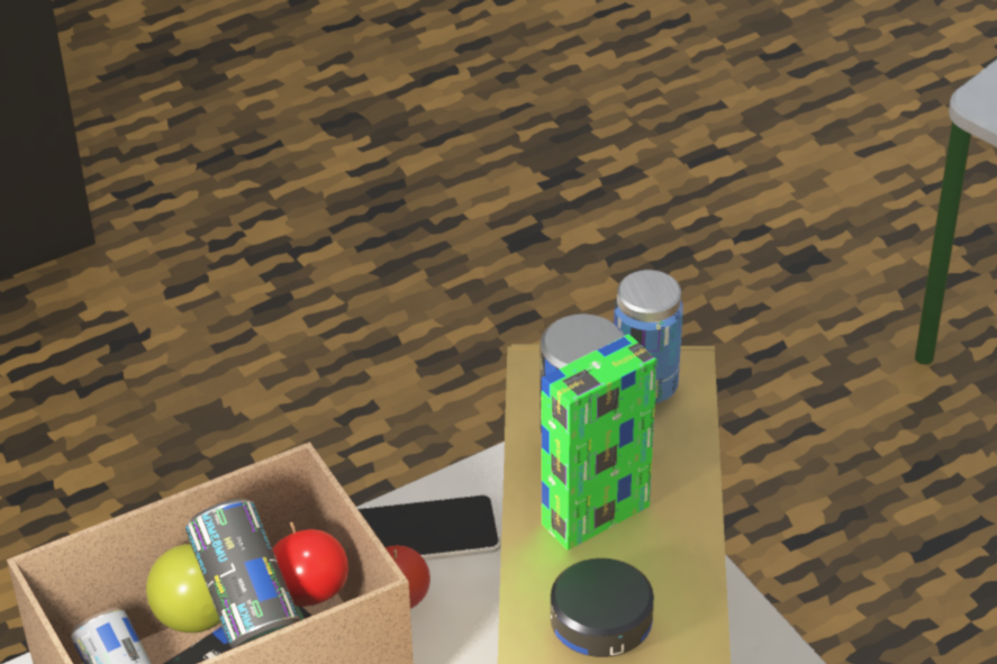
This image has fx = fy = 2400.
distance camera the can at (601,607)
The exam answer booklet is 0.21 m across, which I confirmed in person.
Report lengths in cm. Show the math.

Actual span ≈ 8.3 cm
Opposite edges: (550, 607), (652, 607)
Apparent span = 652 − 550 = 102 px
Distance from the camera = focal length × actual span / apparent span = 2400 × 8.3 / 102 = 195.3 cm
